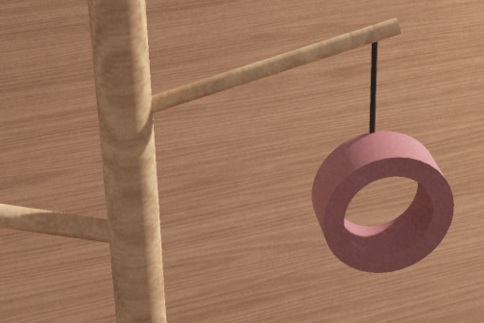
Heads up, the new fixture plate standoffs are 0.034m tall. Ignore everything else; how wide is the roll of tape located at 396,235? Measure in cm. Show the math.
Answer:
Depth ~ 40.7 cm
Edge pixels: (324, 236), (438, 167)
Span in pixels = sqrt((438 - 324)**2 + (236 - 167)**2) = 133 px
Focal length ~ 1180 px
Actual span = depth * span in pixels / focal length = 40.7 * 133 / 1180 = 4.6 cm
